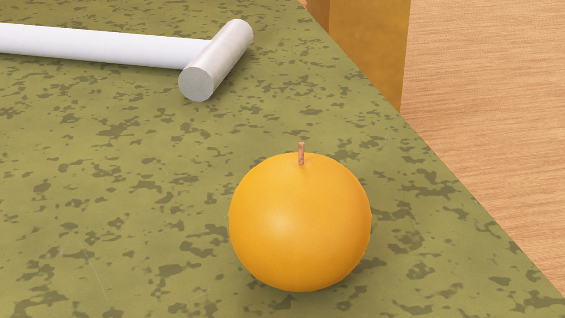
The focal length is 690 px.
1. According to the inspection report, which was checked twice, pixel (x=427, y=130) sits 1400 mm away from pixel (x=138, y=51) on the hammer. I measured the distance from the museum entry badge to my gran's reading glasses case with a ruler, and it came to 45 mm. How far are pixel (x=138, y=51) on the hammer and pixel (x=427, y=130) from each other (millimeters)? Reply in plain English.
As the crow flies, pixel (x=138, y=51) on the hammer to pixel (x=427, y=130) is 1400 mm.
